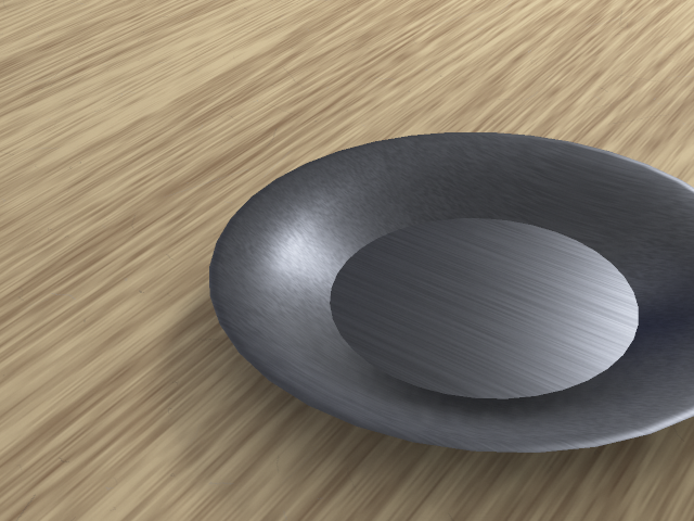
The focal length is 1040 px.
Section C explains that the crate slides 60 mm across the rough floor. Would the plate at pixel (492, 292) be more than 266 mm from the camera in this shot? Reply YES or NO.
YES
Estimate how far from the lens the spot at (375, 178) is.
The distance from the camera to the spot at (375, 178) is 385 mm.
